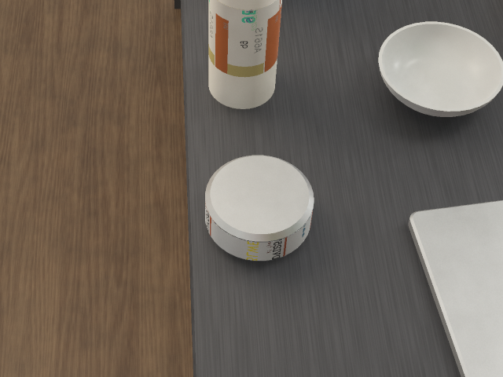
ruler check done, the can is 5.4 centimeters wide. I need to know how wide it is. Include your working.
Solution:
Physical size = 5.4 cm (as stated)
Answer: 5.4 cm
